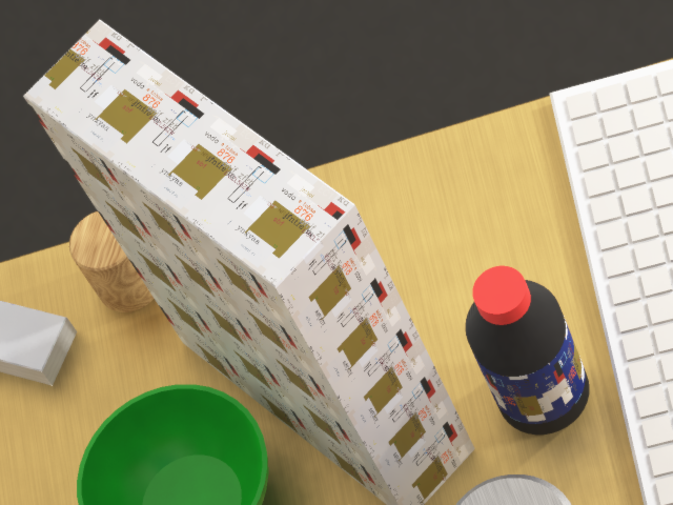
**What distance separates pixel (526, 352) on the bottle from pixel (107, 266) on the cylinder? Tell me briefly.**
~0.29 meters

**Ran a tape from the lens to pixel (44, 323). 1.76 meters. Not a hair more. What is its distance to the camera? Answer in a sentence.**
That's 1.76 meters.

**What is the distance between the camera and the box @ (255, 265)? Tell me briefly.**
1.42 meters from the camera.

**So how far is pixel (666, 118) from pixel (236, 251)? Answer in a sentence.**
I get 0.4 meters.

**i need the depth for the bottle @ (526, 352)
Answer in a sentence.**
The depth is 1.58 meters.

